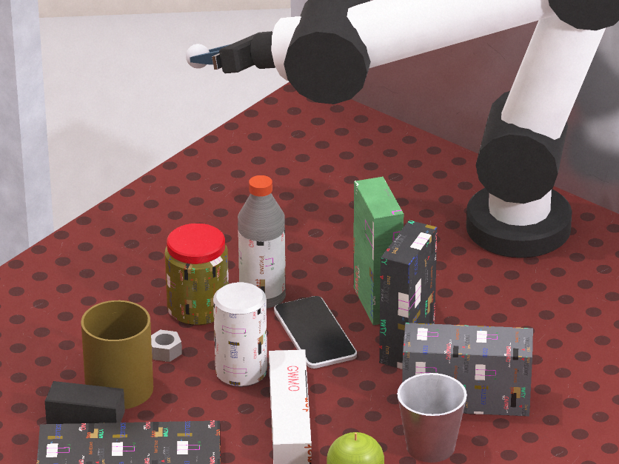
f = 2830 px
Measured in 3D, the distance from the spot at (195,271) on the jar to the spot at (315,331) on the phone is 0.18 m.
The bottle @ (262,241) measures 0.06 m across.
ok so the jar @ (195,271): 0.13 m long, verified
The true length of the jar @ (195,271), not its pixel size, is 0.13 m.
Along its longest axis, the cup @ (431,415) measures 0.11 m.
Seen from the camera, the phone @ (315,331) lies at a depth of 3.62 m.
